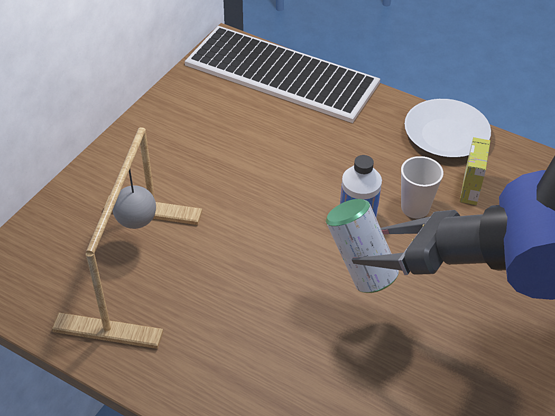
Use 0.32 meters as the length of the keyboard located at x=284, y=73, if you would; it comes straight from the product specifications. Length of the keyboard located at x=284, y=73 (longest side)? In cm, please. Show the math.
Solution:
Actual span ≈ 32.0 cm (as stated)
No estimate is needed, so the answer is 32.0 cm.
